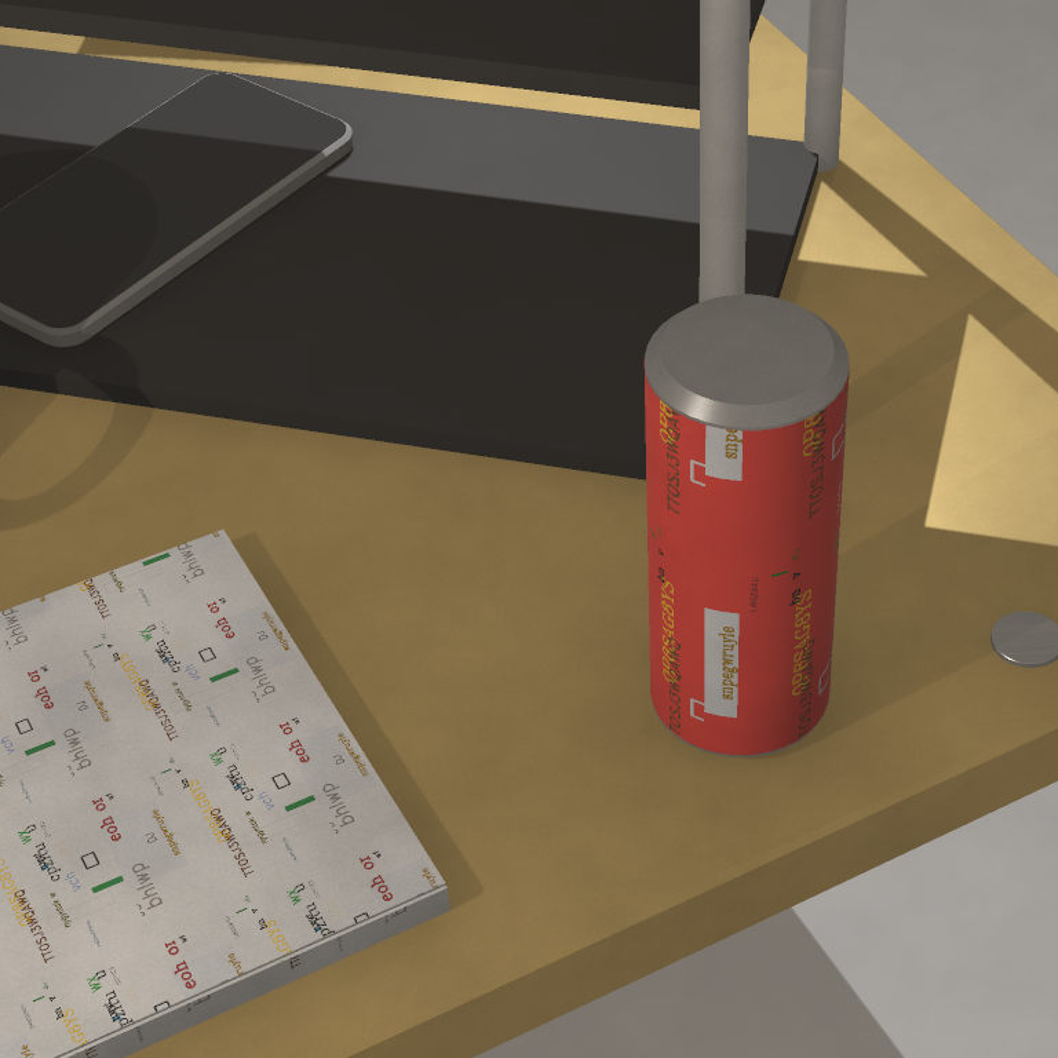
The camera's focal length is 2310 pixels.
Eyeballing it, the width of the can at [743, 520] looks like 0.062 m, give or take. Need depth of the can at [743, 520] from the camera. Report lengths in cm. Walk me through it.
True span ≈ 5.1 cm
Edge pixels: (648, 526), (839, 526)
Apparent span = 839 − 648 = 191 px
Depth = focal length × true span / apparent span = 2310 × 5.1 / 191 = 61.7 cm
